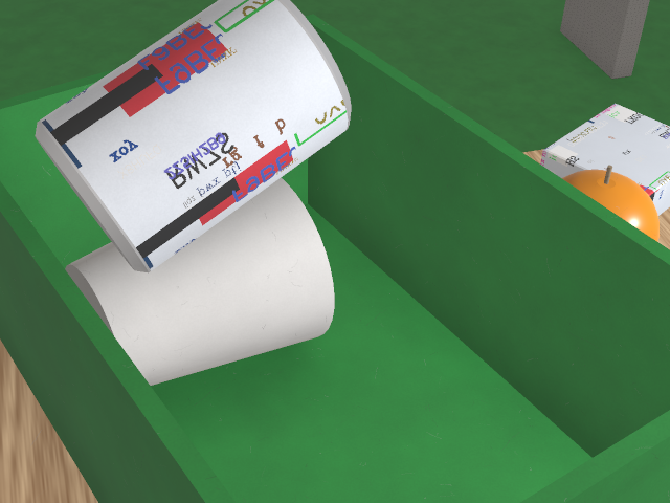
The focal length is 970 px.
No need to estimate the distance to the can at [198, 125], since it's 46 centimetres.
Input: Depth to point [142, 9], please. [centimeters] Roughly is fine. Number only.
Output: 339
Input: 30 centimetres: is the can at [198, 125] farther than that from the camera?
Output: yep
